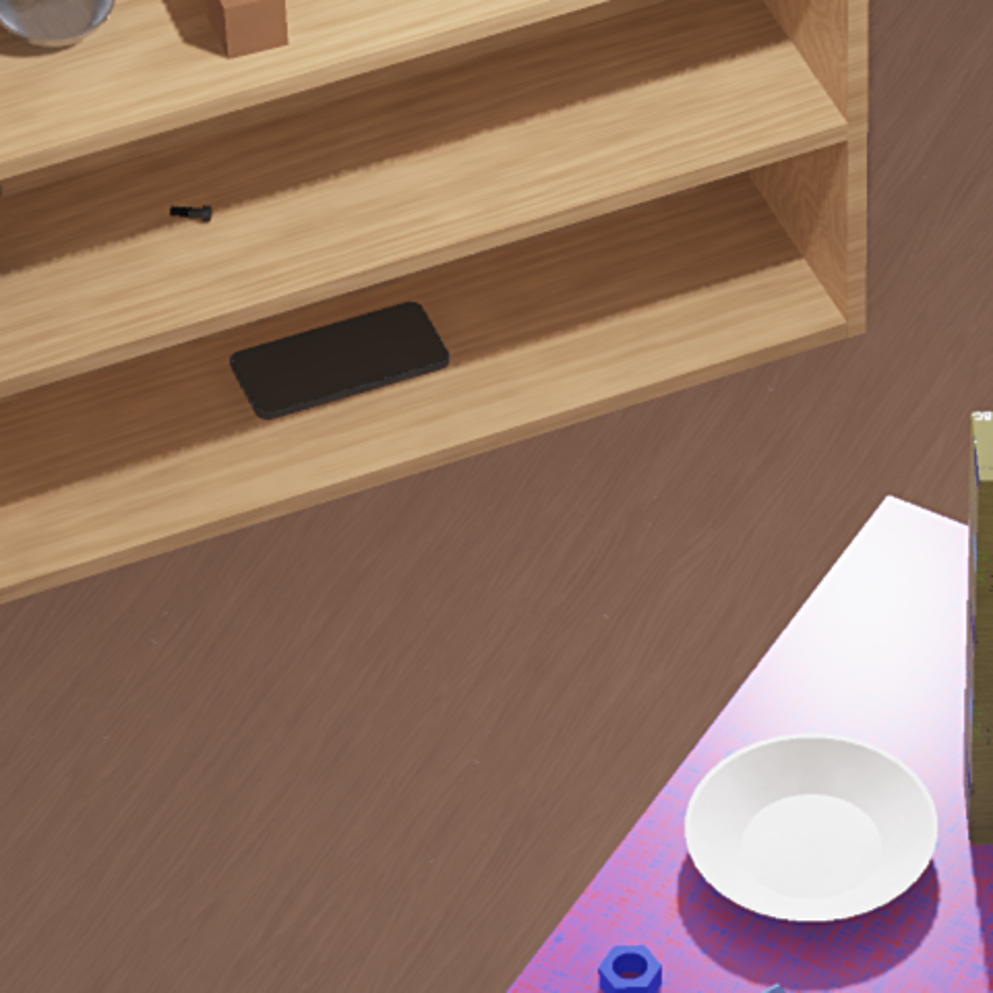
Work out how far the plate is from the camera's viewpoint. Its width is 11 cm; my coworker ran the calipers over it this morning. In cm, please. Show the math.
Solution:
True span = 11.0 cm, as given
Opposite edges: (685, 827), (936, 827)
Apparent span = 936 − 685 = 251 px
Focal length ≈ 6710 px
Depth = focal length × true span / apparent span = 6710 × 11.0 / 251 = 294.1 cm
